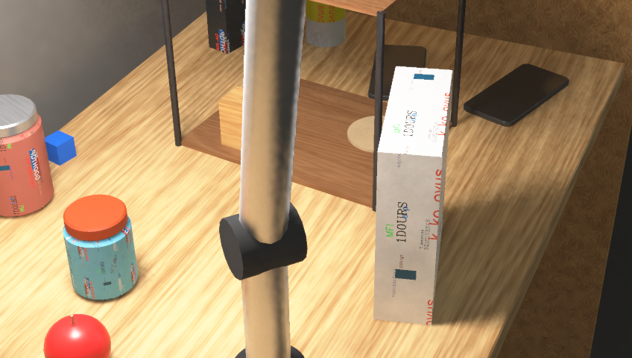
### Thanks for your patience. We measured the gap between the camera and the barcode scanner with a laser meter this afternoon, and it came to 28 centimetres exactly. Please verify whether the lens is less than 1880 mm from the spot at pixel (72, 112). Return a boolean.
true

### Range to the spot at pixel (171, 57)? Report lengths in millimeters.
It's 1304 mm away.

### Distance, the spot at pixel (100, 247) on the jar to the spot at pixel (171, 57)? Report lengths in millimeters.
About 313 mm apart.

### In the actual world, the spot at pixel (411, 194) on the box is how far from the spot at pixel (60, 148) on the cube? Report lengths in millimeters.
roughly 525 mm

